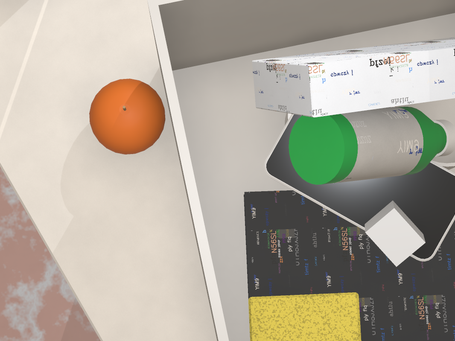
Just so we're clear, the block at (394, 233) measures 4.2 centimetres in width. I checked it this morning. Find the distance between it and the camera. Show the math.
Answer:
Real size = 4.2 cm (your figure)
Edges: (376, 213), (412, 253)
Apparent size = √((412 - 376)² + (253 - 213)²) = 54 px
Focal length ≈ 1180 px
Depth = focal length · real size / apparent size = 1180 · 4.2 / 54 = 91.8 cm
